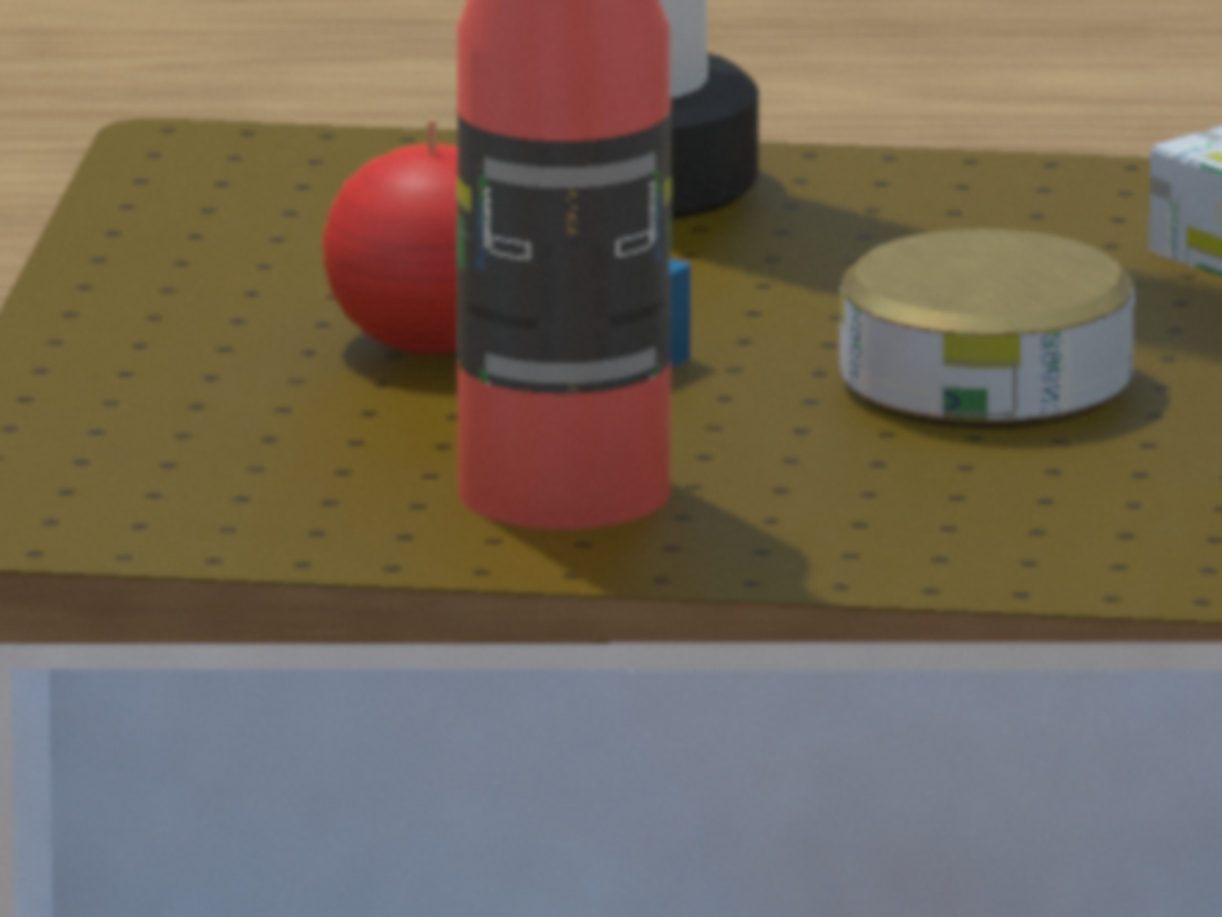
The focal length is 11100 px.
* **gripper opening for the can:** 0.08 meters
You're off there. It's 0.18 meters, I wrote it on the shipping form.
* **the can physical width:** 0.18 meters
